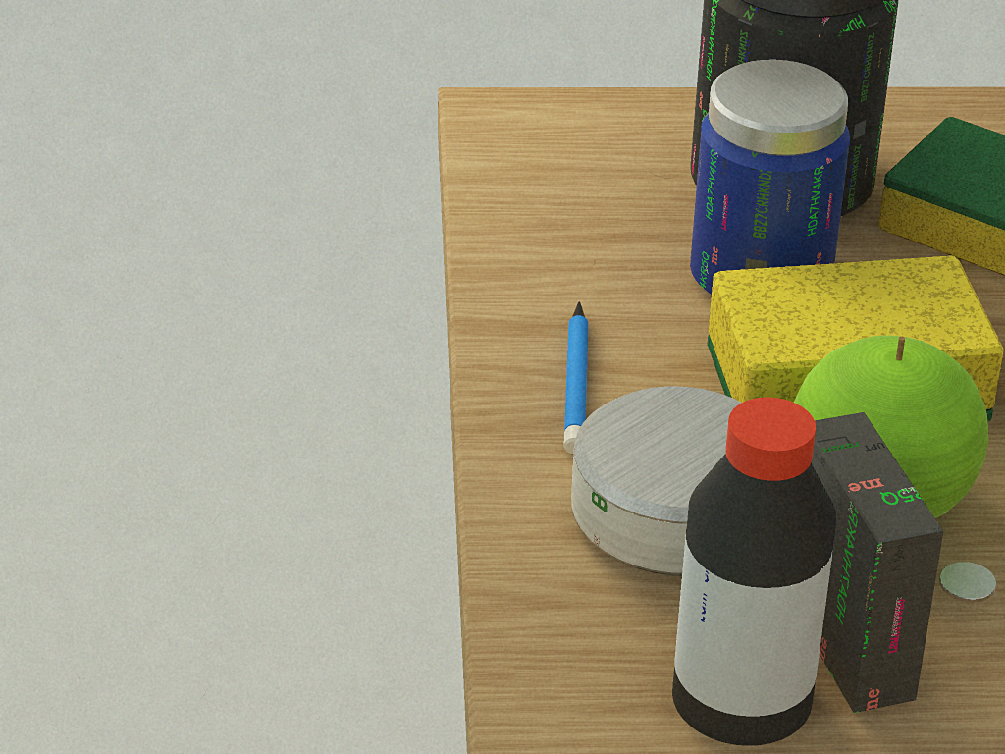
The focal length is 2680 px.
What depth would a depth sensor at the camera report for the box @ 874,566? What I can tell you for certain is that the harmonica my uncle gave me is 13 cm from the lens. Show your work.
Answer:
Physical size ≈ 10.3 cm
Edges: (873, 427), (886, 705)
Size in pixels = sqrt((886 - 873)^2 + (705 - 427)^2) = 278 px
Depth = focal length * physical size / size in pixels = 2680 * 10.3 / 278 = 99.3 cm
